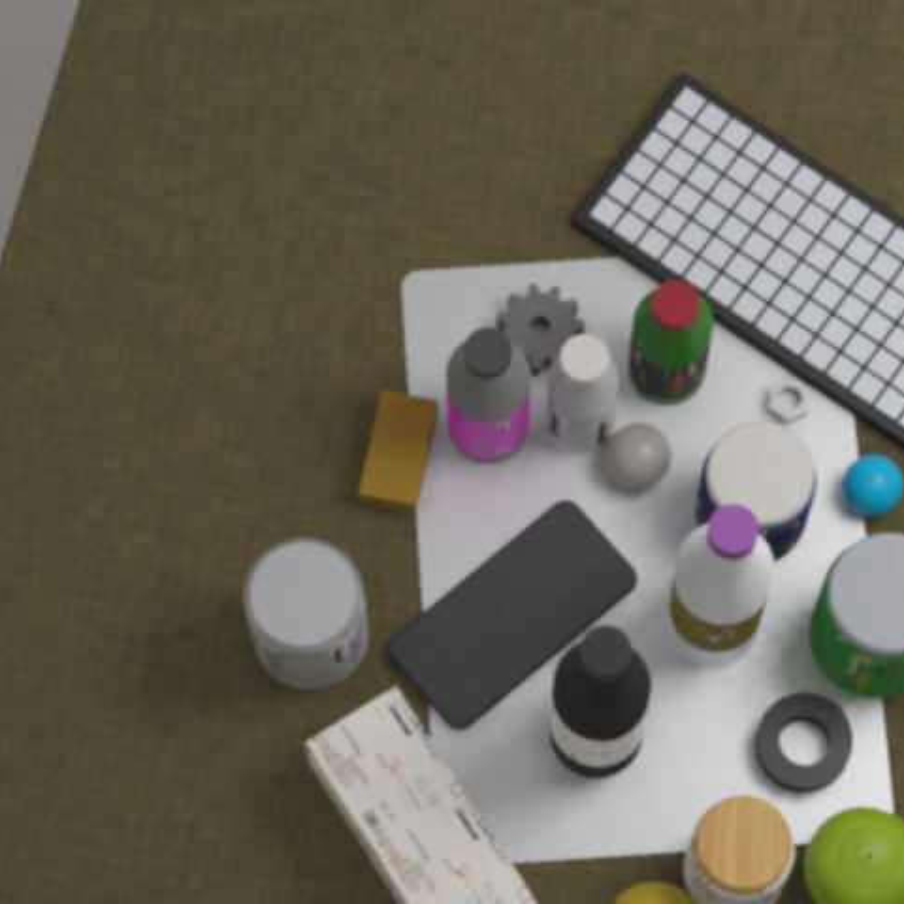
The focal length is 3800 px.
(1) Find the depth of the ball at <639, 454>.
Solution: 2.45 m.
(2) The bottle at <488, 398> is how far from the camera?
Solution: 2.37 m.
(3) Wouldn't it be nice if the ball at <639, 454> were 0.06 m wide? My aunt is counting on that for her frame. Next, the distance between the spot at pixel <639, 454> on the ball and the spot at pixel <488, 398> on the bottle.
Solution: 0.13 m.
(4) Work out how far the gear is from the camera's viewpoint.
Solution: 2.5 m.
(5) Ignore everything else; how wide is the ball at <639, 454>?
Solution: 0.04 m.
